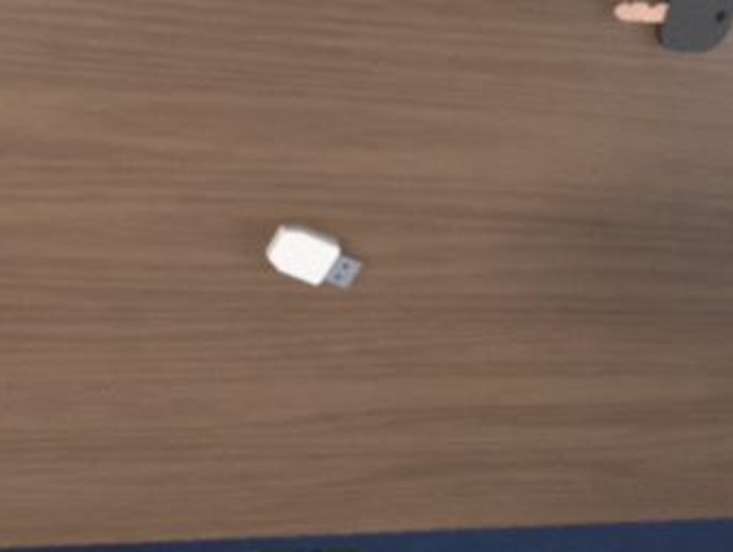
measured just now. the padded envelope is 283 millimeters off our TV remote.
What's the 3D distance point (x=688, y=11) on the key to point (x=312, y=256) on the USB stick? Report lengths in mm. Around 153 millimeters.
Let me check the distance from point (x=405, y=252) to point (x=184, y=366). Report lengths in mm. 100 millimeters
